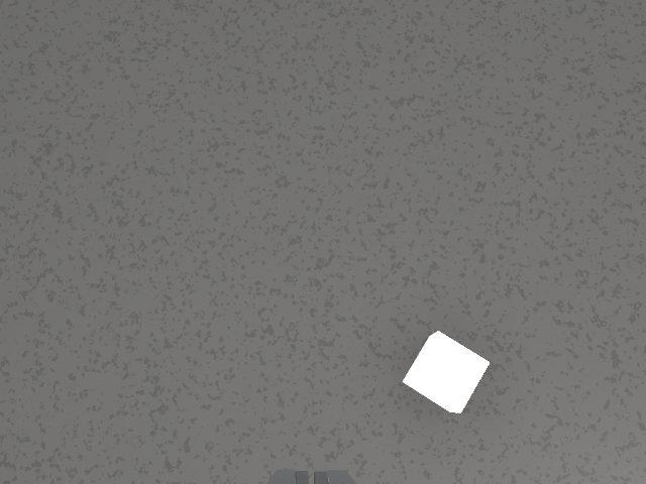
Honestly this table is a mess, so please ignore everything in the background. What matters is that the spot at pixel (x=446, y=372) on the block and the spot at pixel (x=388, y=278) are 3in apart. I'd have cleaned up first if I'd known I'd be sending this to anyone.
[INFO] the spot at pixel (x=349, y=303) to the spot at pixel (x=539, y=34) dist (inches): 9
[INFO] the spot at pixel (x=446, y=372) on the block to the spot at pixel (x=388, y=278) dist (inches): 3
